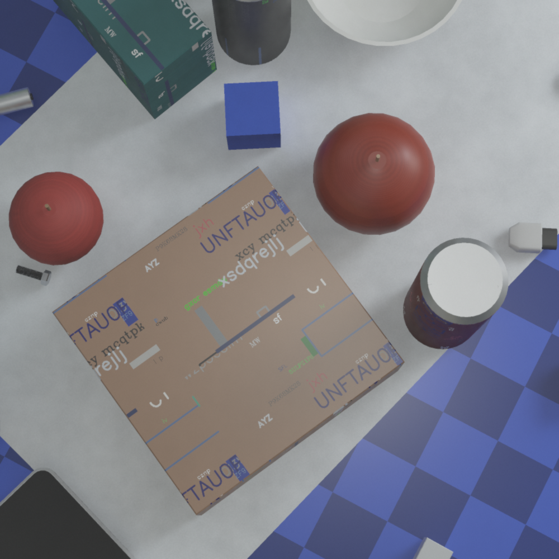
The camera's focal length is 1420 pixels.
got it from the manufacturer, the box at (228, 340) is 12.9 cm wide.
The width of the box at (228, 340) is 12.9 cm.
